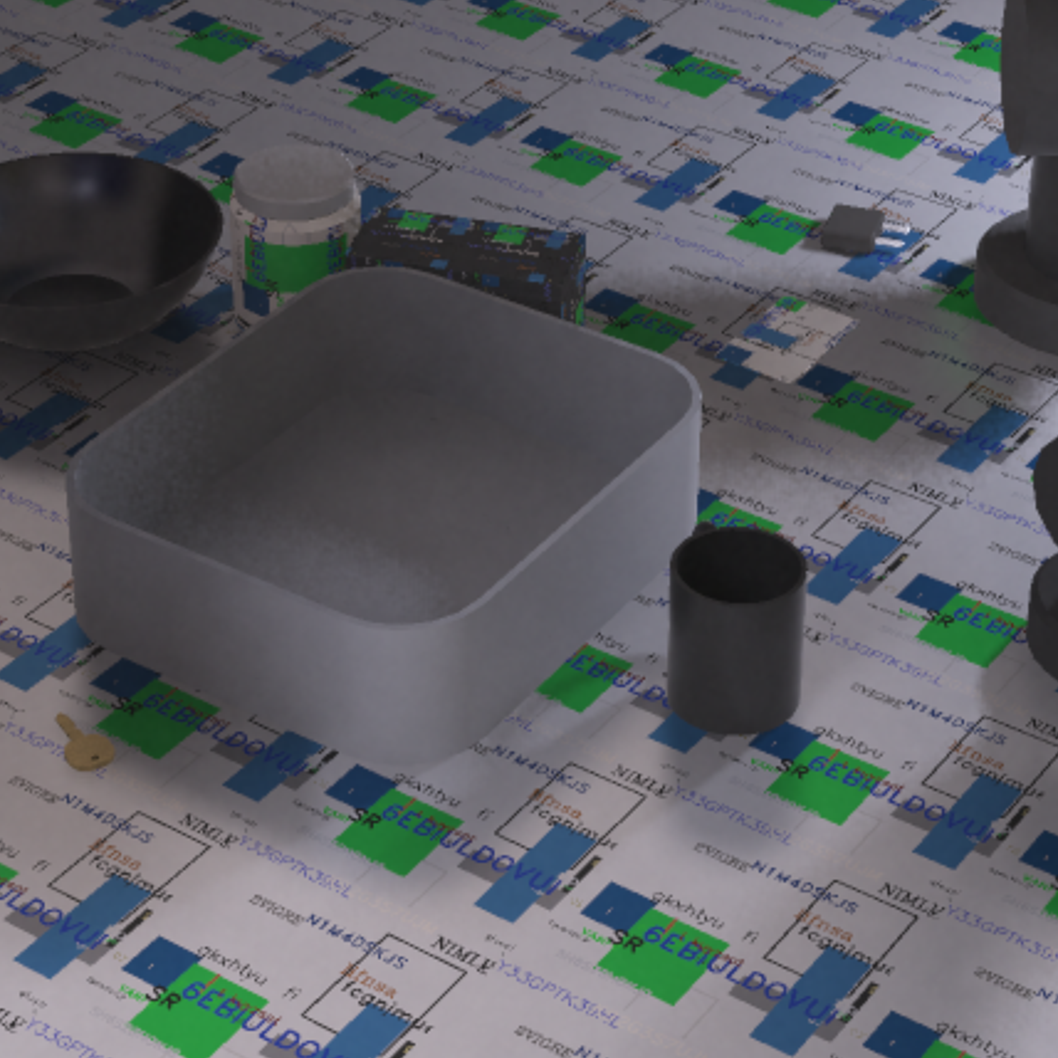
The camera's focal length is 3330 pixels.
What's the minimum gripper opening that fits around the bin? 29 cm.
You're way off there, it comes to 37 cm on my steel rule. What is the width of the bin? 37 cm.
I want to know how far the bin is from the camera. 236 cm.
